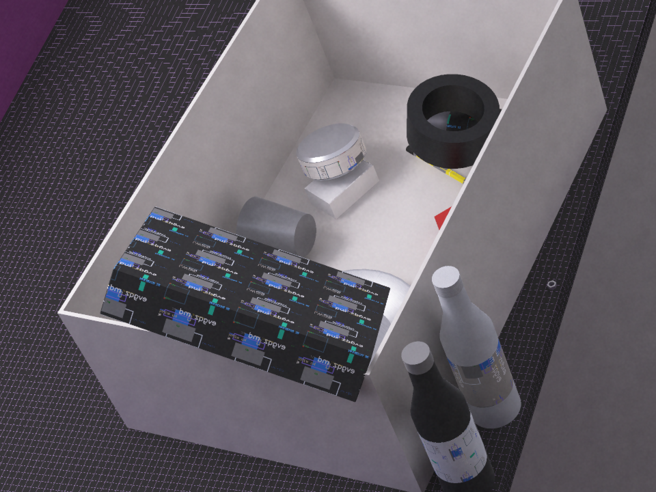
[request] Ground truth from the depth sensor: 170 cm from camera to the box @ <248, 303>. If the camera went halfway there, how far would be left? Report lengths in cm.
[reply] 85 cm
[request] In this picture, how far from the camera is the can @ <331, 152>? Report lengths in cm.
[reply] ~204 cm
